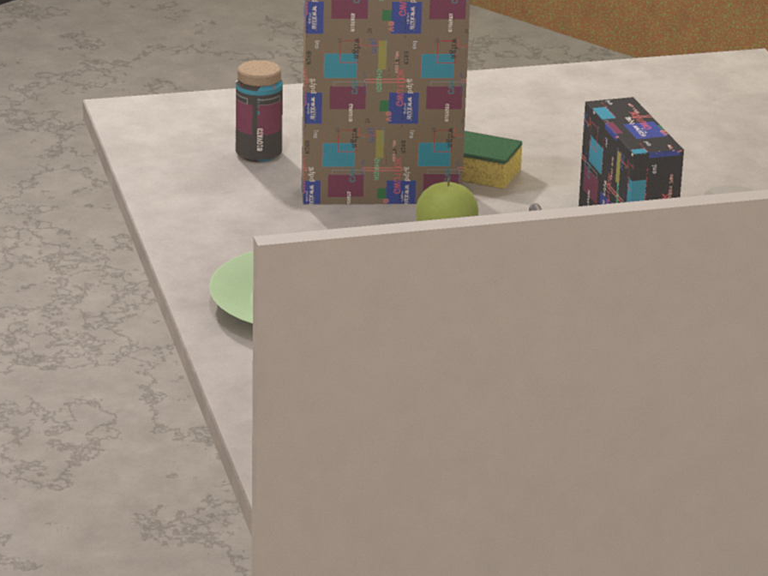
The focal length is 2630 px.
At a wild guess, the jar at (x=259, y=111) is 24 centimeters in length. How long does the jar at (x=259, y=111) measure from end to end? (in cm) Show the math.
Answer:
Distance ≈ 340.1 cm
Edge pixels: (259, 60), (259, 162)
Size in pixels = 162 - 60 = 102 px
Physical size = distance × size in pixels / focal length = 340.1 × 102 / 2630 = 13.2 cm
